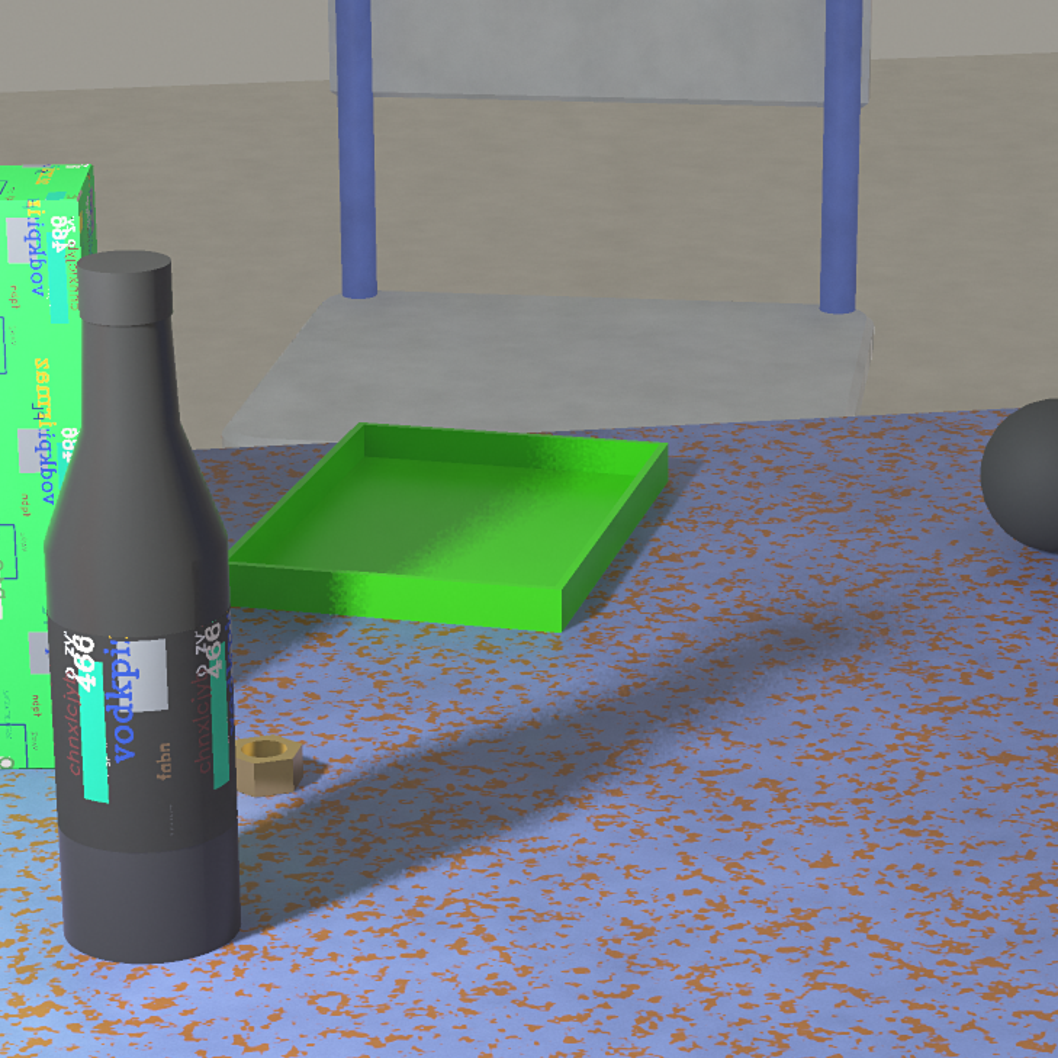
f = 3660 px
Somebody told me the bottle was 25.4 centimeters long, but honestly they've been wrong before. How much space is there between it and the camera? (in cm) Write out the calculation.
Real size ~ 23.6 cm
Edges: (124, 250), (151, 962)
Size in pixels = sqrt((151 - 124)**2 + (962 - 250)**2) = 713 px
Distance from the camera = focal length * real size / size in pixels = 3660 * 23.6 / 713 = 121.1 cm
